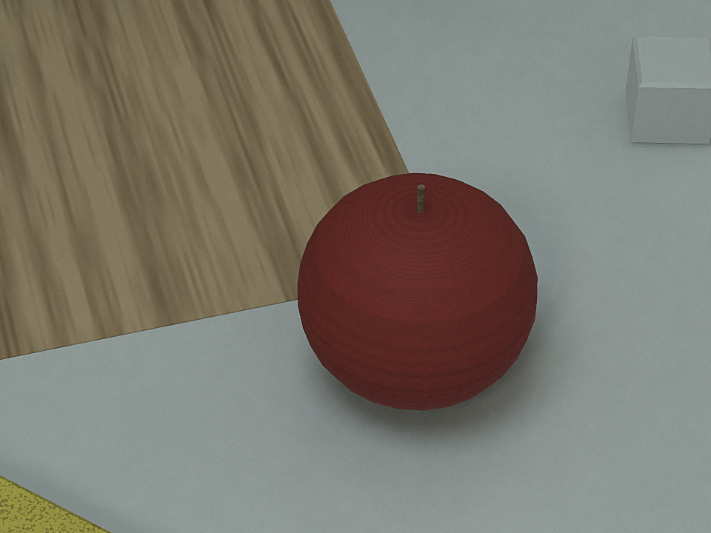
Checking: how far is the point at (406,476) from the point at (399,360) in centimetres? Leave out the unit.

4.6

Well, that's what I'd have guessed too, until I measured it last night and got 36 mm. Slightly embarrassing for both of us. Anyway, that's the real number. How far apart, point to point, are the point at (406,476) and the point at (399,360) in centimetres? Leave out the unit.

3.6

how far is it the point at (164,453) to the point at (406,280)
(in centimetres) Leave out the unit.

8.2

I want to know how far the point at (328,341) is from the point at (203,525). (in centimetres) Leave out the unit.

5.6

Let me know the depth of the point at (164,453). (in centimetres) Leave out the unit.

52.5

